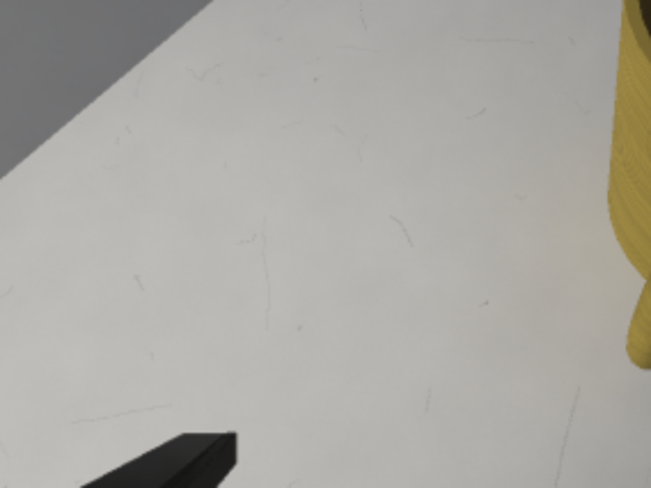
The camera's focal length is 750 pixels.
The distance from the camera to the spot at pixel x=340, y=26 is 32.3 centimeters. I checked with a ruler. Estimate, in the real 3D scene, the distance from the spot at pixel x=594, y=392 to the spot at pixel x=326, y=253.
10.6 centimeters
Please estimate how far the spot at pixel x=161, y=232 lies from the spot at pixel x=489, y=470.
15.1 centimeters
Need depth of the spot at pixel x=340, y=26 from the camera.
32.3 centimeters
